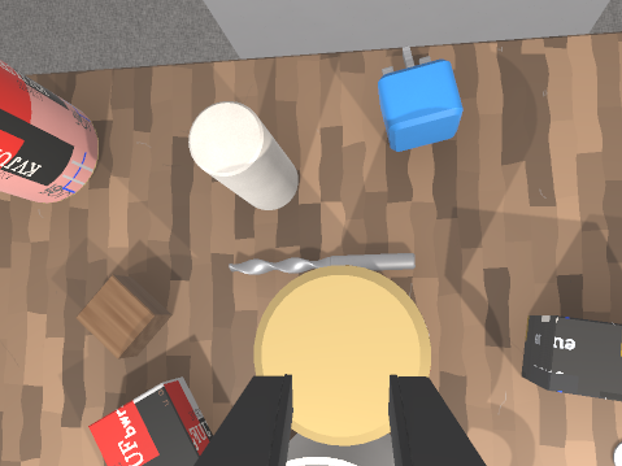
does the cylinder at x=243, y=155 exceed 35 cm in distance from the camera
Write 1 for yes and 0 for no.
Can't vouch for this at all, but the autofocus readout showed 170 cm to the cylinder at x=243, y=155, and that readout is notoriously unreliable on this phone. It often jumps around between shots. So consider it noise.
0
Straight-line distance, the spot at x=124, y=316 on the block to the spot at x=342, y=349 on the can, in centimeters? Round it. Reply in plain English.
The distance is about 17 cm.
